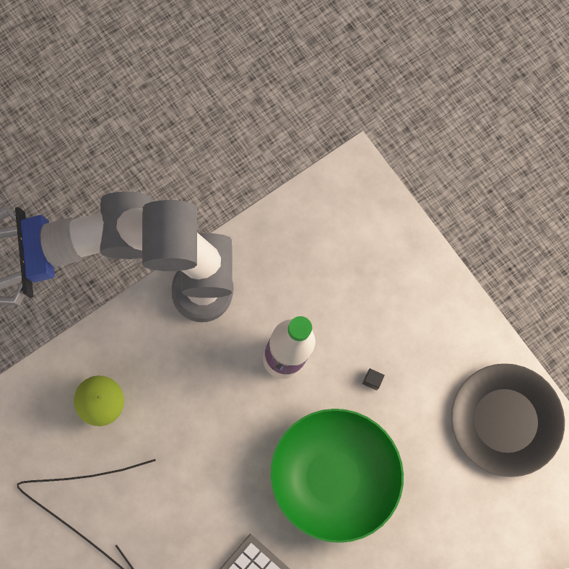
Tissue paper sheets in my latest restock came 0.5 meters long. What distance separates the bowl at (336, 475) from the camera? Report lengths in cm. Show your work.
Physical span: about 18.5 cm
Edge pixels: (271, 475), (403, 475)
Apparent span = 403 - 271 = 132 px
Focal length: about 1410 px
Distance = focal length * physical span / apparent span = 1410 * 18.5 / 132 = 197.6 cm
